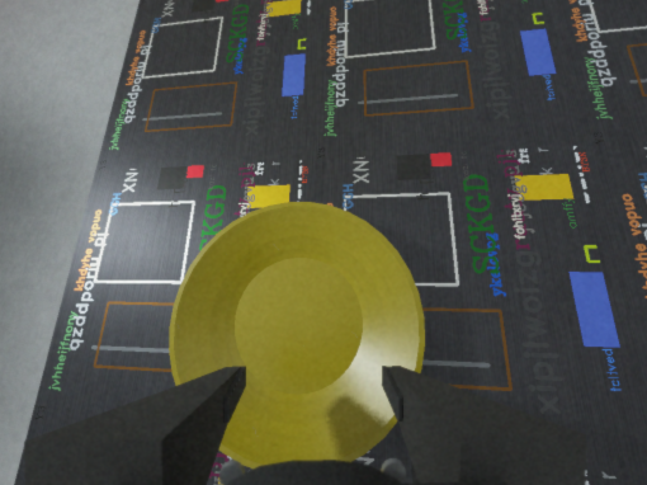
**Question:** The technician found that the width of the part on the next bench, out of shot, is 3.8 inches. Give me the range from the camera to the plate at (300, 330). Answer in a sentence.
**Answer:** The depth is 6.6 inches.

